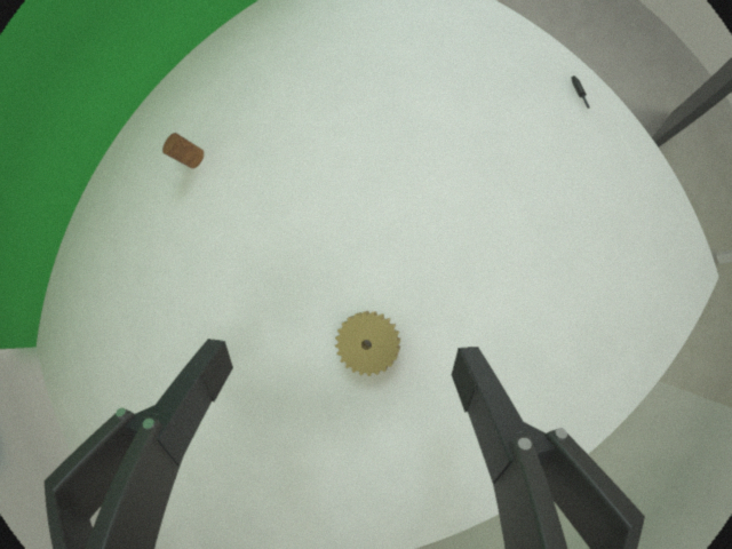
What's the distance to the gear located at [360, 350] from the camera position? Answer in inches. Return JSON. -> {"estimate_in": 7.6}
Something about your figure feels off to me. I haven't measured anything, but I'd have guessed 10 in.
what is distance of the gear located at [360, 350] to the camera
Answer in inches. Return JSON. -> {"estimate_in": 7.6}
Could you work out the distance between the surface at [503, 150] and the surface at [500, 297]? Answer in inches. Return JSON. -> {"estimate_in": 4.9}
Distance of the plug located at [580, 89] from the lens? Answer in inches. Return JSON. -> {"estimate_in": 6.8}
